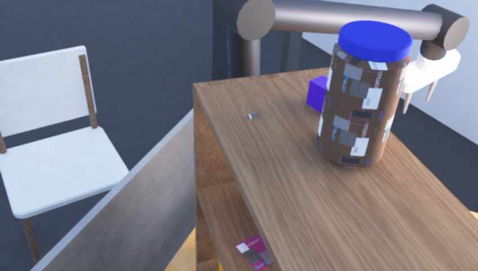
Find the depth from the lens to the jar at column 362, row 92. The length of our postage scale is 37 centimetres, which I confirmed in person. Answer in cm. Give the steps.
True size ~ 15.6 cm
Edge pixels: (338, 164), (381, 22)
Size in pixels = sqrt((381 - 338)**2 + (164 - 22)**2) = 148 px
Focal length ~ 450 px
Depth = focal length * true size / size in pixels = 450 * 15.6 / 148 = 47.4 cm
